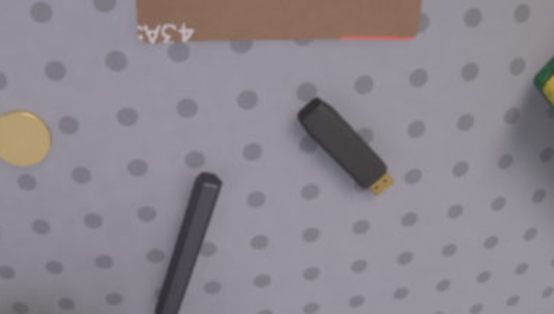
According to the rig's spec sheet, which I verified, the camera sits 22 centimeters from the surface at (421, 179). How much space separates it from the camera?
22 centimeters

